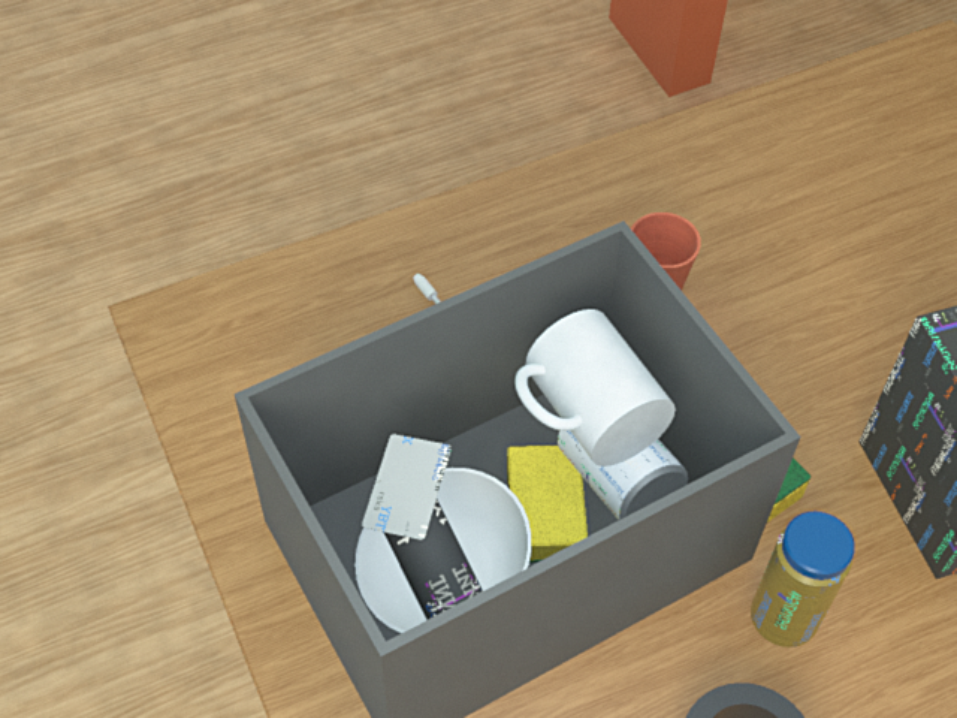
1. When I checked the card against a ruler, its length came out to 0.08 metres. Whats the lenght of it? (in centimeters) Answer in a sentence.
It's 8 cm long.
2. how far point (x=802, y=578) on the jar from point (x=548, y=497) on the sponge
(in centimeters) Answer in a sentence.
It comes to 24.6 cm.
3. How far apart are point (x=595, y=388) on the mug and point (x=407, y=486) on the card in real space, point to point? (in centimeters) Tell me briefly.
Straight line: 17.2 cm.
